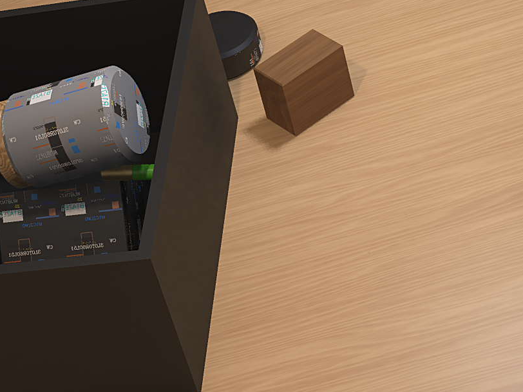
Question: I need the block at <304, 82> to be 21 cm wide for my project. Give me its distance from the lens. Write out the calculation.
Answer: Real size ≈ 9.7 cm
Edges: (264, 109), (344, 55)
Size in pixels = sqrt((344 - 264)^2 + (109 - 55)^2) = 97 px
Focal length ≈ 1790 px
Depth = focal length * real size / size in pixels = 1790 * 9.7 / 97 = 179.0 cm
